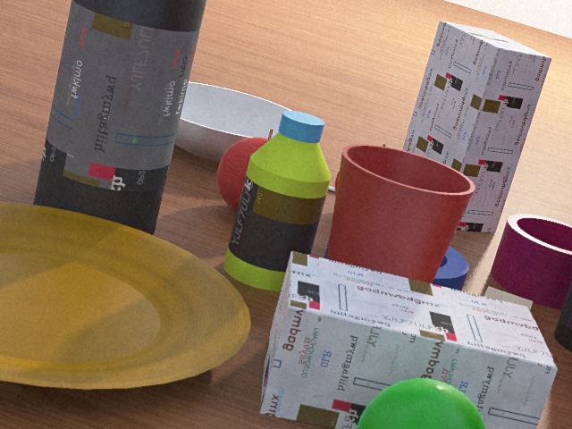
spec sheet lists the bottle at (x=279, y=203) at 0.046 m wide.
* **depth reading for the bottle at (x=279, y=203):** 0.612 m
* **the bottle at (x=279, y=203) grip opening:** 0.046 m
